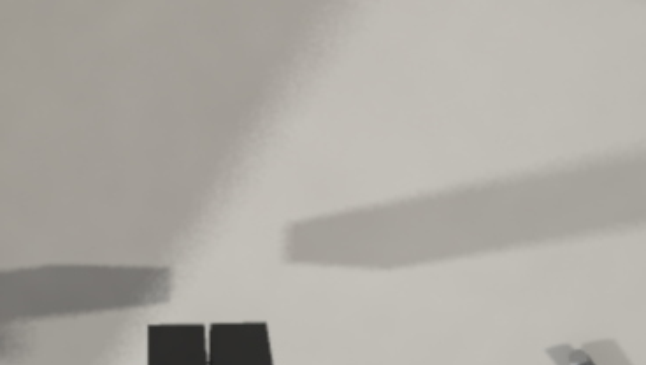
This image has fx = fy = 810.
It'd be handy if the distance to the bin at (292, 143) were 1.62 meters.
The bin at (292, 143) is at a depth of 0.15 meters.
